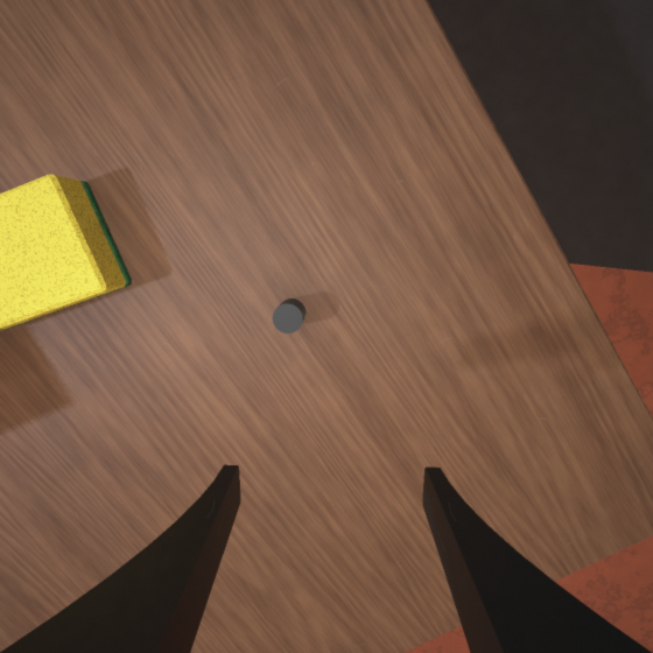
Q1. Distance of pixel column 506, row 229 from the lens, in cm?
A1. 22

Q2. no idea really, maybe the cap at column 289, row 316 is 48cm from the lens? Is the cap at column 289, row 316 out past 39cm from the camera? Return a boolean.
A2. false

